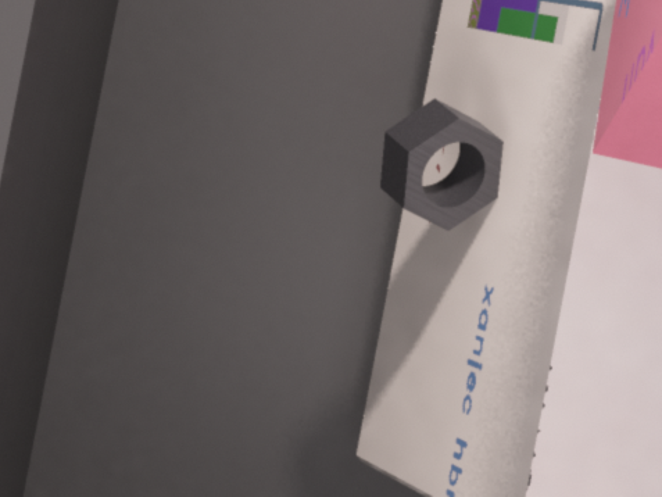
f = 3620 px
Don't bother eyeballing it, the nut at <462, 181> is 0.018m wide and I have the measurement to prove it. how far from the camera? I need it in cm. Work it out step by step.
Actual size ≈ 1.8 cm (given)
Edge pixels: (385, 135), (498, 195)
Size in pixels = √((498 − 385)² + (195 − 135)²) = 128 px
Depth = focal length × actual size / size in pixels = 3620 × 1.8 / 128 = 50.9 cm
